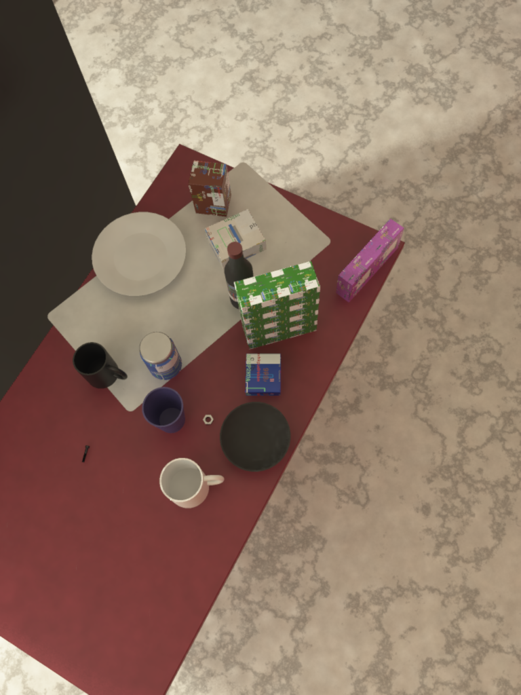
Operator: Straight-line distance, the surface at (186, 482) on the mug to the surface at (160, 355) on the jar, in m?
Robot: 0.27
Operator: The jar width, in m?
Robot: 0.07
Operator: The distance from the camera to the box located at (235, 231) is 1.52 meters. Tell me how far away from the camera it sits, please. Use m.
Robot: 1.52
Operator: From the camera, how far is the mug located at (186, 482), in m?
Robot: 1.36
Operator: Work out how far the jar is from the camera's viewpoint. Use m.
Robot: 1.34
